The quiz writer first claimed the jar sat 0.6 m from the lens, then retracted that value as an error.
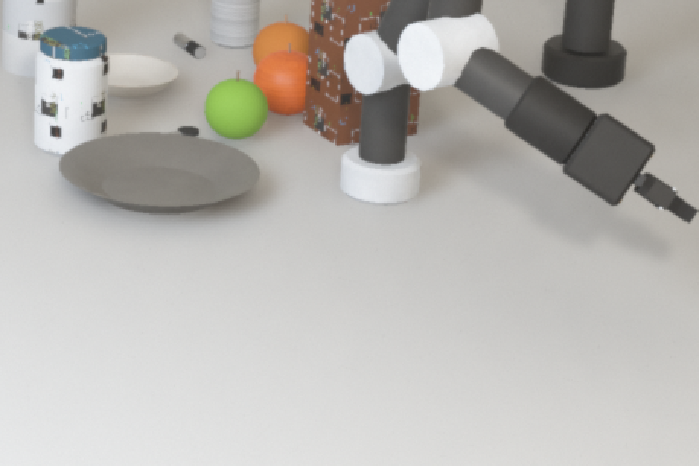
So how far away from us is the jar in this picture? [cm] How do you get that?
True size ≈ 11.5 cm
Edges: (69, 148), (73, 27)
Size in the image = √((73 − 69)² + (148 − 27)²) = 121 px
Focal length ≈ 2600 px
Distance from the camera = focal length × true size ÷ size in the image = 2600 × 11.5 ÷ 121 = 247.1 cm
